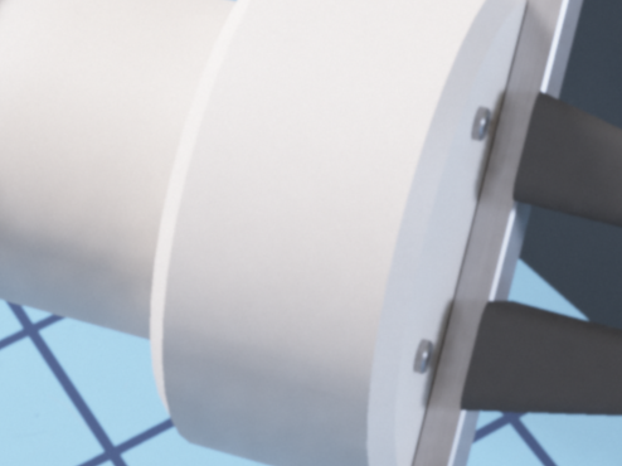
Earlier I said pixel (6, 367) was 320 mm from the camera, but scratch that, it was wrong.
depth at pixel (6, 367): 643 mm
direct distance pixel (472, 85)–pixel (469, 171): 17 mm
